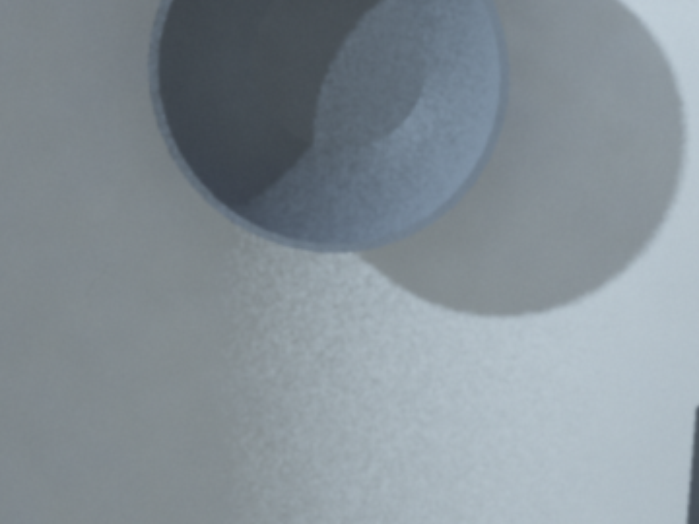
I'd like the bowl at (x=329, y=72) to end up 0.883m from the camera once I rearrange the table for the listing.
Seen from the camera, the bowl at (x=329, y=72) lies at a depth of 0.376m.
